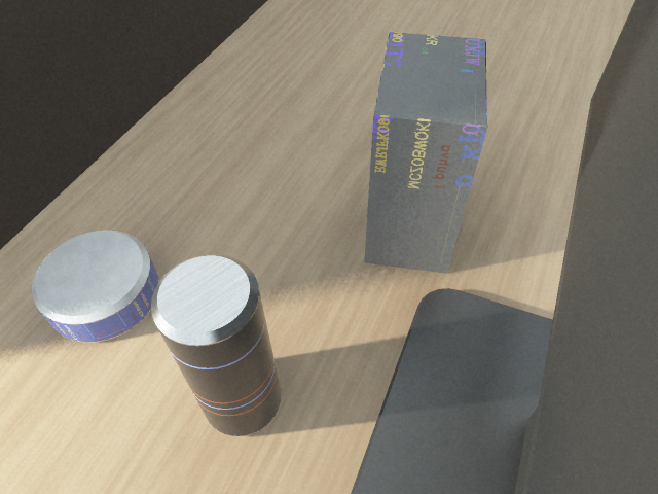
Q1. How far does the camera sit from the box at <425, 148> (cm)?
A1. 33 centimetres

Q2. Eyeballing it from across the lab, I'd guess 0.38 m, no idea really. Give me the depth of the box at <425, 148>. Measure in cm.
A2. 33 centimetres

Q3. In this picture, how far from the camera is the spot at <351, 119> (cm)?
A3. 54.8 centimetres

